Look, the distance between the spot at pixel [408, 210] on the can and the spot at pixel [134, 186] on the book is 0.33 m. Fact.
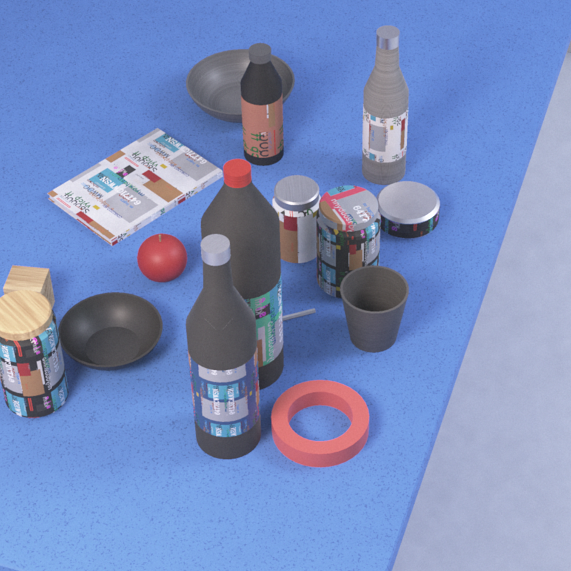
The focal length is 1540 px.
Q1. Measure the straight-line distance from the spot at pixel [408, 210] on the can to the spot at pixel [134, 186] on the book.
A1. 0.33 m

